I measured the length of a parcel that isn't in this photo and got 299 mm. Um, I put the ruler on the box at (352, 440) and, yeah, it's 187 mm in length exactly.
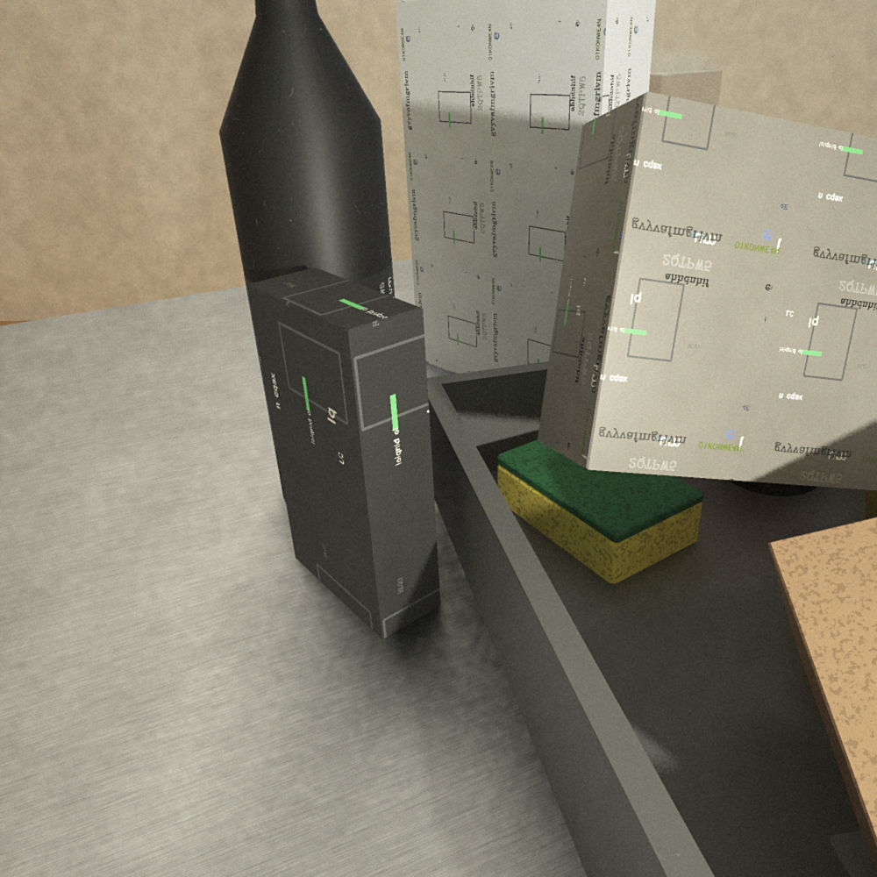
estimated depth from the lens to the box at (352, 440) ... 342 mm.
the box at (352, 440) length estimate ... 187 mm.
